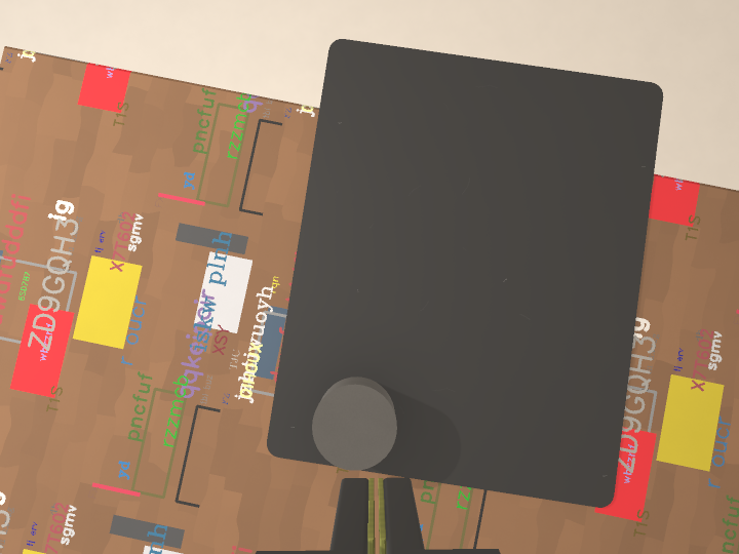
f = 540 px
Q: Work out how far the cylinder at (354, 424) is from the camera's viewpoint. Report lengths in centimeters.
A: approximately 28.5 cm
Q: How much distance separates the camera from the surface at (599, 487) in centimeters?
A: approximately 31.2 cm
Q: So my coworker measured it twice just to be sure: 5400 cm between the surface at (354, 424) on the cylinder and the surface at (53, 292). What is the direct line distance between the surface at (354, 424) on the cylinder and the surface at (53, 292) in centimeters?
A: Roughly 19.8 cm. The 5400 cm figure must have the wrong number or unit.
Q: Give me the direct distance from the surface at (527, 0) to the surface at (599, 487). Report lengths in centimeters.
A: approximately 117.2 cm
